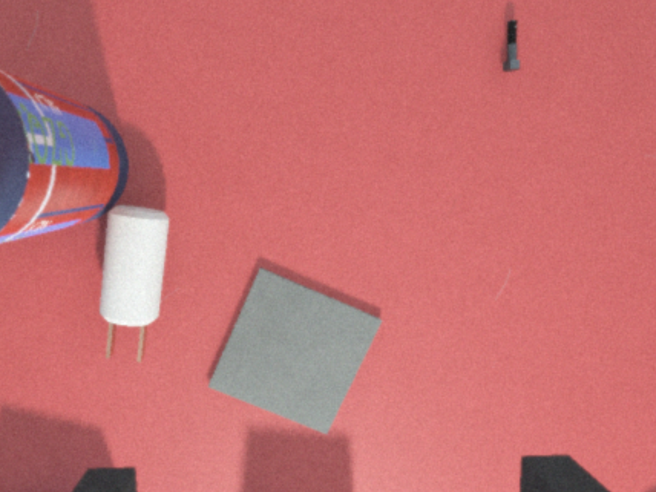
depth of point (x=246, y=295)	8.6 in
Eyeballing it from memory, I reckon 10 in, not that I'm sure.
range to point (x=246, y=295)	8.6 in
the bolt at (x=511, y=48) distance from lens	8.5 in
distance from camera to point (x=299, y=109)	8.3 in
